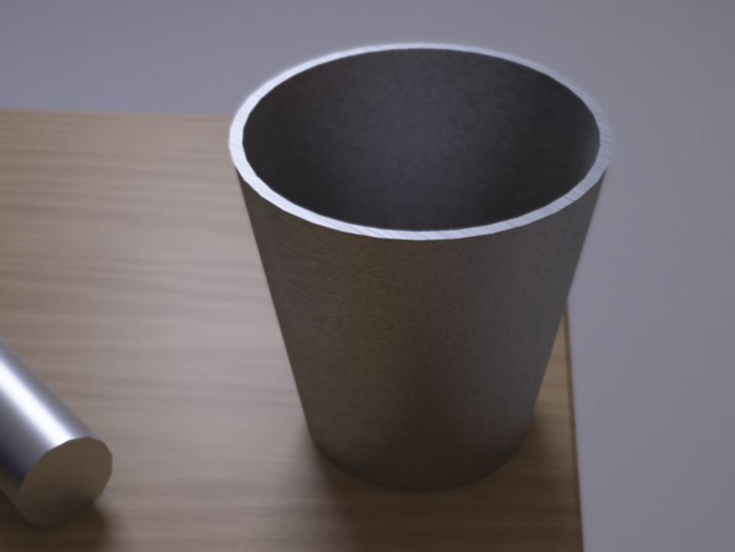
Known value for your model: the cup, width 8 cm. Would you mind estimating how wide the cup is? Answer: 8 cm
